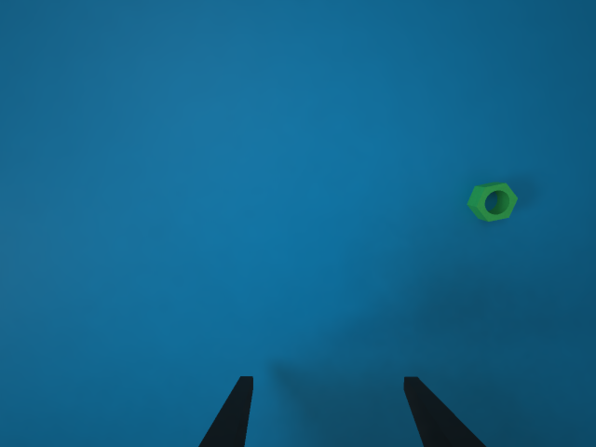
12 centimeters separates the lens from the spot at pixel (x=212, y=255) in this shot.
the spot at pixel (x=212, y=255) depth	12 centimeters.
